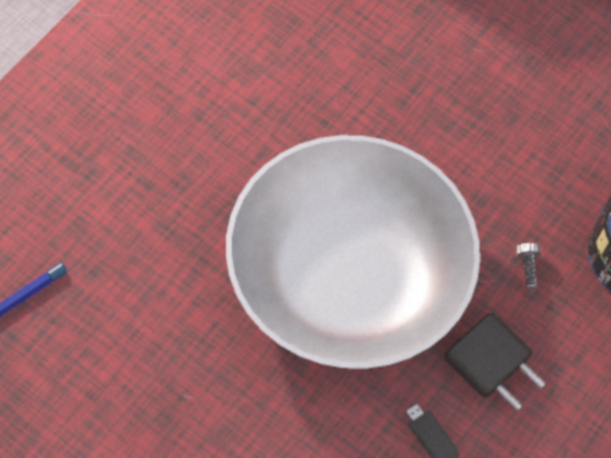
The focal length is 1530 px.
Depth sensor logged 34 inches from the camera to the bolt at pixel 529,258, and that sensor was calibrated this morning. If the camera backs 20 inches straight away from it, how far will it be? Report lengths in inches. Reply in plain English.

That would be 54 inches.

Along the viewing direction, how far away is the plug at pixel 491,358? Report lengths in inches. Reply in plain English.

The depth of the plug at pixel 491,358 is 32.8 inches.

